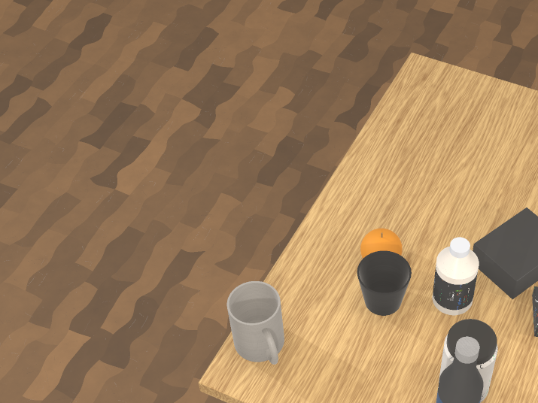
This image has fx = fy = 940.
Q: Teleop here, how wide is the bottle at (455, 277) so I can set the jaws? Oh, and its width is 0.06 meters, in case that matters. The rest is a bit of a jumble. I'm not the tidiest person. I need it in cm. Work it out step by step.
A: True size ≈ 6.0 cm, as given
No estimate is needed, so the answer is 6.0 cm.
